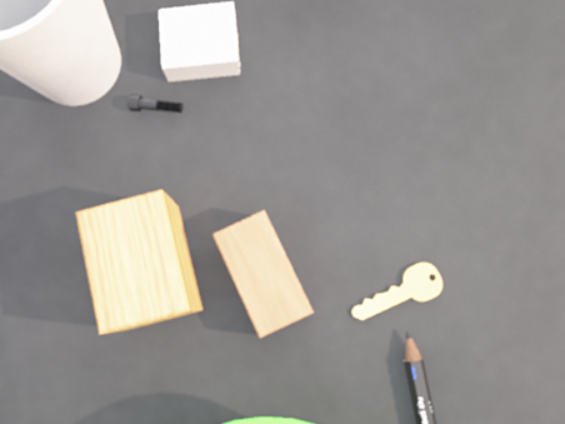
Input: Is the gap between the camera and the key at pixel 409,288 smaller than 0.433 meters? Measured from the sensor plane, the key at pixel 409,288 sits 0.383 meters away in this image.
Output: yes
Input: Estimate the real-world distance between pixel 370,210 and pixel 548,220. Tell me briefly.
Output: Pixel 370,210 and pixel 548,220 are 0.121 meters apart.
